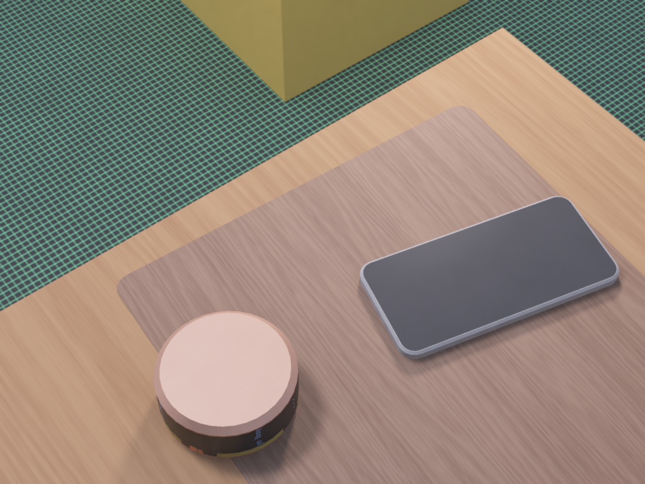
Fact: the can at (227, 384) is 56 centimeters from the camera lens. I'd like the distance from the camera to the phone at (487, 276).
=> 62.6 centimeters
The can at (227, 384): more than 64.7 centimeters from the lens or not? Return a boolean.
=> False
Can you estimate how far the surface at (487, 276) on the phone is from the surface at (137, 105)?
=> 117.8 centimeters
